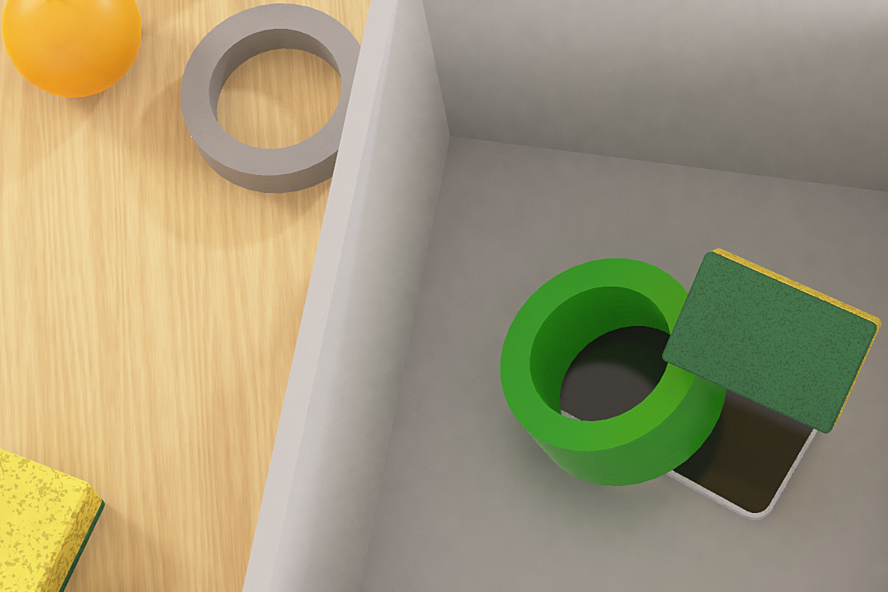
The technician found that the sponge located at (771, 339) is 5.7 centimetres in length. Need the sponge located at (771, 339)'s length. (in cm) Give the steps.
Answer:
Physical span = 5.7 cm (as stated)
There's nothing to calculate: the length is 5.7 cm.
